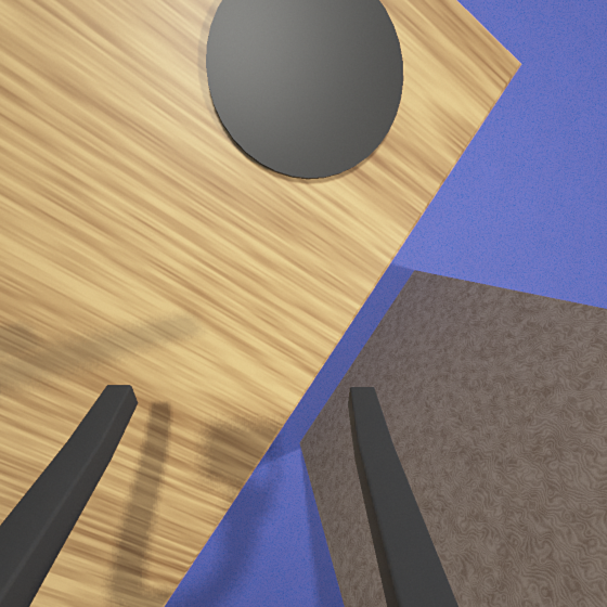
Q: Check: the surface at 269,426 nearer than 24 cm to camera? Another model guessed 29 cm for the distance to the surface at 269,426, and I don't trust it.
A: Yep
